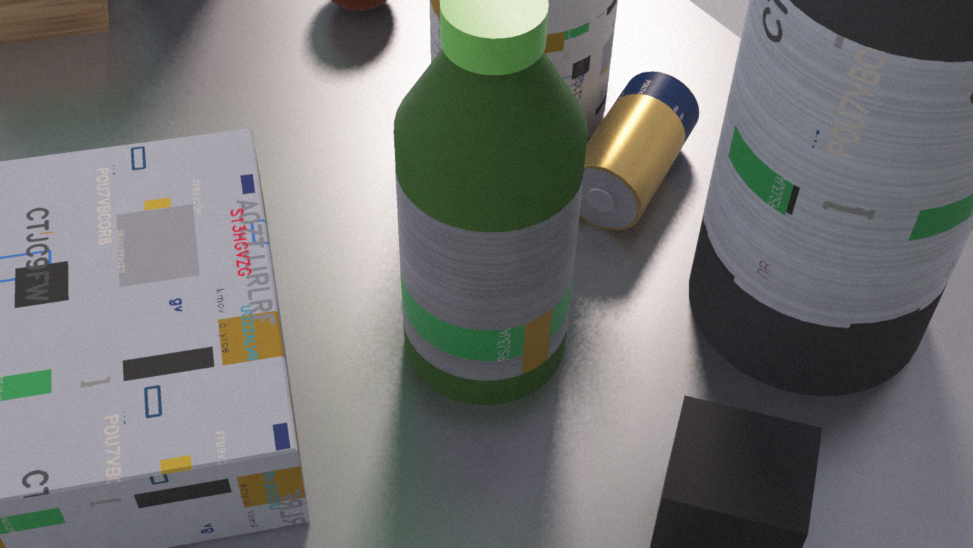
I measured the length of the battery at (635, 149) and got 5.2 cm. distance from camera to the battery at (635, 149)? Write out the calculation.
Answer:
True size = 5.2 cm (as stated)
Edges: (588, 221), (675, 77)
Size in pixels = sqrt((675 - 588)**2 + (221 - 77)**2) = 168 px
Focal length ~ 1290 px
Depth = focal length * true size / size in pixels = 1290 * 5.2 / 168 = 39.9 cm
